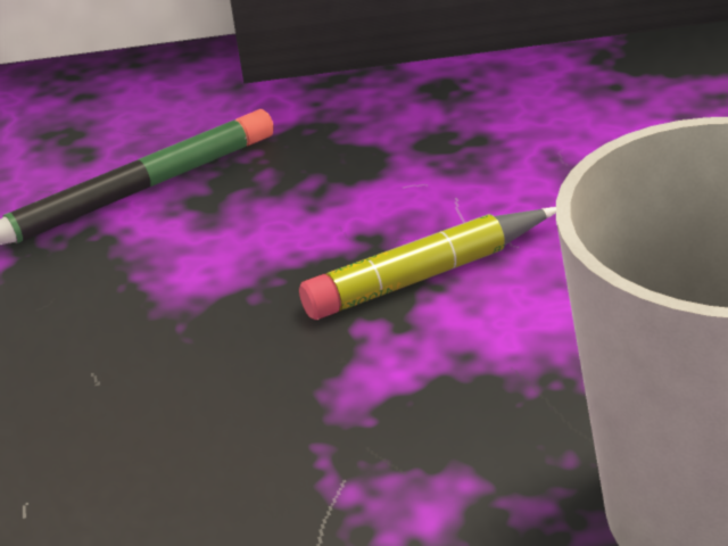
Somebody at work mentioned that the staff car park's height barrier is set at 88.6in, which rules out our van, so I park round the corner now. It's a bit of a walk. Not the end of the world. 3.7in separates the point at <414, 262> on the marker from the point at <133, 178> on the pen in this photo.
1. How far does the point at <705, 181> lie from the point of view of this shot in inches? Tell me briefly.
Depth: 9.9in.
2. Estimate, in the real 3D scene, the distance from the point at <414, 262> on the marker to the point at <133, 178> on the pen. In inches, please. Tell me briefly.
From what you told me, 3.7in.
